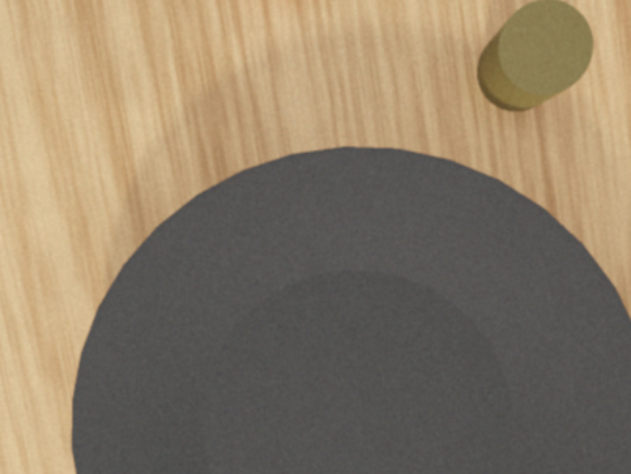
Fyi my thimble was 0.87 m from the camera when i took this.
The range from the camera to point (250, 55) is 0.253 m.
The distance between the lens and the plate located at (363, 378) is 0.252 m.
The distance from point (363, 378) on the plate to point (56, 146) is 0.182 m.
